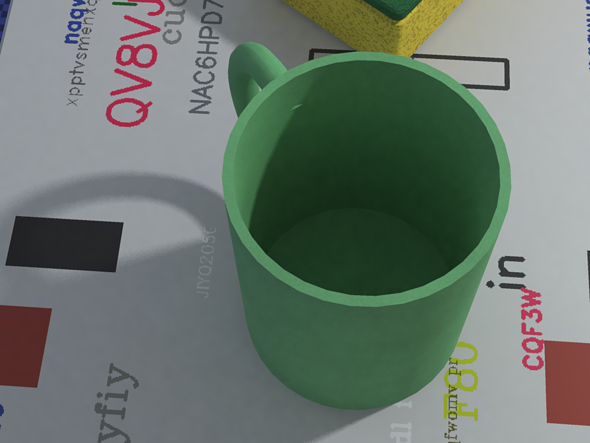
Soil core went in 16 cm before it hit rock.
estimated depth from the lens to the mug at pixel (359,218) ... 37.9 cm.
